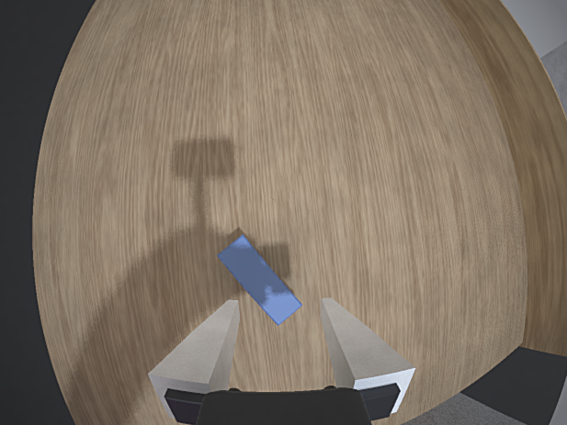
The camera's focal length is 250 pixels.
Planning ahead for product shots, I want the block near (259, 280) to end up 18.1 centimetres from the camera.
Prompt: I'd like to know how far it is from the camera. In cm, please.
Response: 22.1 cm

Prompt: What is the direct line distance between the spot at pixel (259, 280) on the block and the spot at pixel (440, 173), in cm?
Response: 29.5 cm

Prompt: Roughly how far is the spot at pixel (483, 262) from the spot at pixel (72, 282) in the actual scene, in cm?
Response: 58.2 cm

